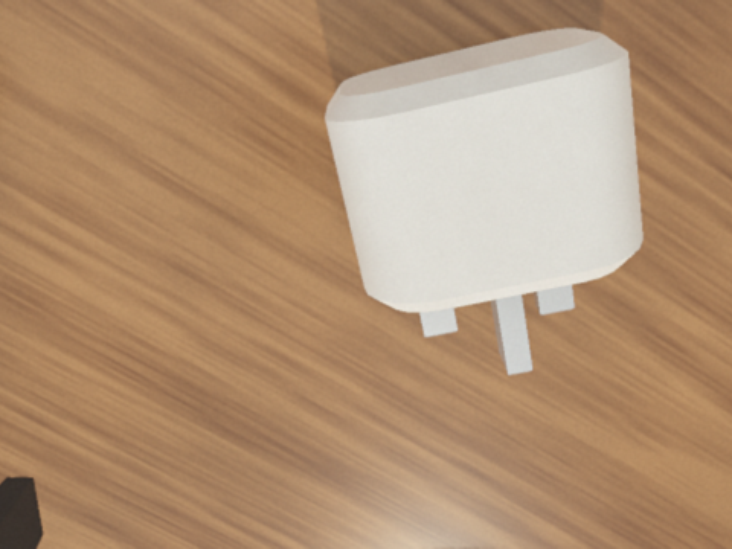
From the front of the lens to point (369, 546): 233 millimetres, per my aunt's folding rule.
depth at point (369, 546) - 233 millimetres
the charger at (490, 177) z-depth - 139 millimetres
